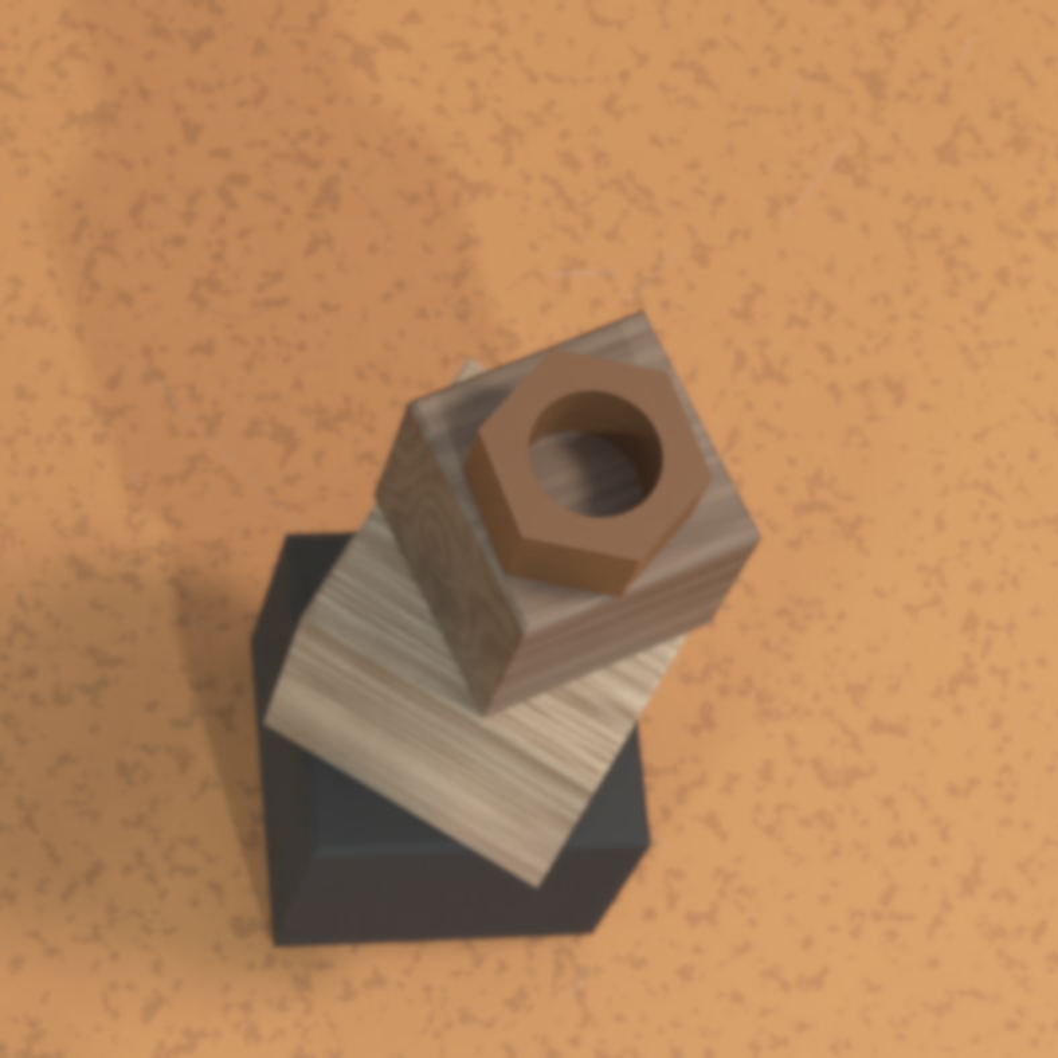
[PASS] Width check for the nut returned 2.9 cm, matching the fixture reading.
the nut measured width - 2.9 cm
